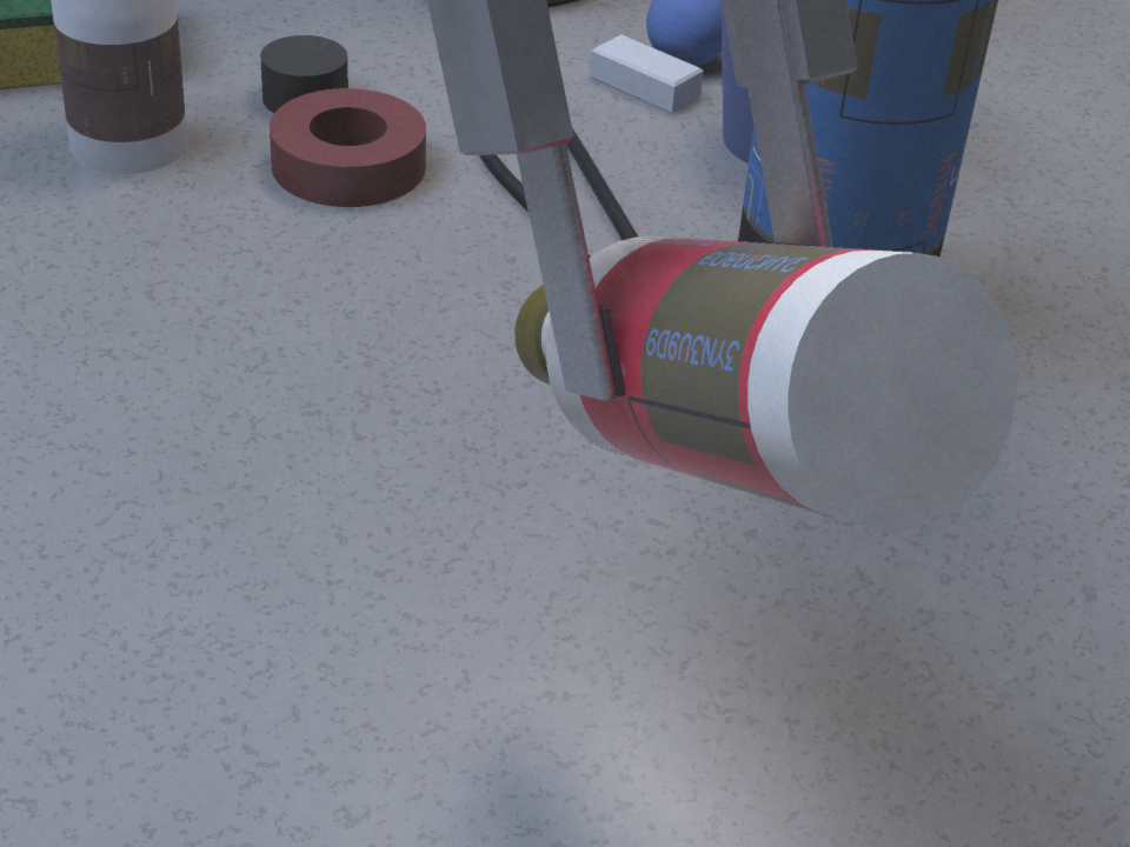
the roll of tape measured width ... 0.062 m
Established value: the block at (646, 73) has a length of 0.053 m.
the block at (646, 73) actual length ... 0.053 m
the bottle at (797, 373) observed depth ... 0.359 m
